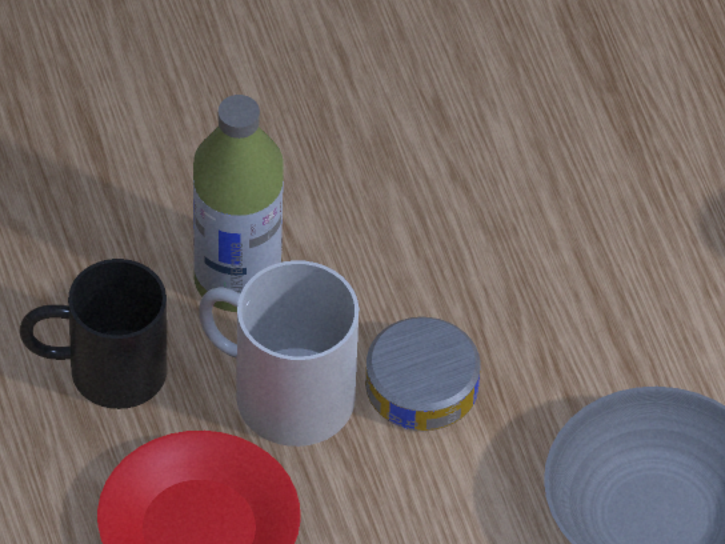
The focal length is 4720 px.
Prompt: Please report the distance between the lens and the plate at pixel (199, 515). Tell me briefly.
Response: 346 cm, roughly.

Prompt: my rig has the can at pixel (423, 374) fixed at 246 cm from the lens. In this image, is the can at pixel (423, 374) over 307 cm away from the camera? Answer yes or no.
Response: No.

